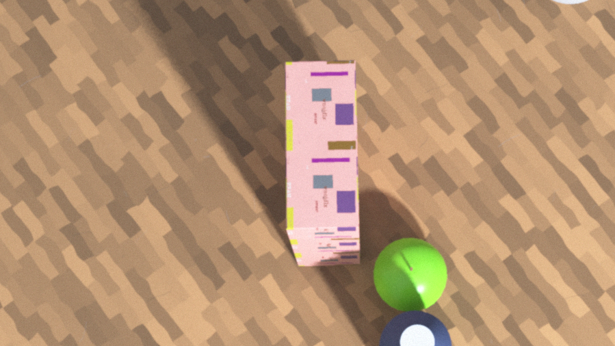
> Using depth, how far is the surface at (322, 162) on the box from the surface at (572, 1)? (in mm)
398 mm.
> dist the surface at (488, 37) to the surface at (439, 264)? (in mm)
264 mm.
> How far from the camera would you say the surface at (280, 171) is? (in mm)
1395 mm.
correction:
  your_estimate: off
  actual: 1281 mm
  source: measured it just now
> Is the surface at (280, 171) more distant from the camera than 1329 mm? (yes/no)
No.
